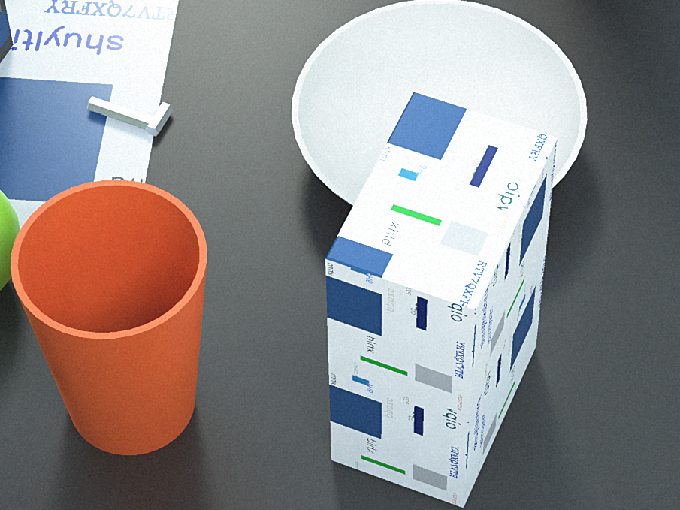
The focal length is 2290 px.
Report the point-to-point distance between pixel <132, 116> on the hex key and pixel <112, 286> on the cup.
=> 137 mm
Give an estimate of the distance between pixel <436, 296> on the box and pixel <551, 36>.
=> 314 mm
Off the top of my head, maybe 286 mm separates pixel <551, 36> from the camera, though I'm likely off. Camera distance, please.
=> 1155 mm
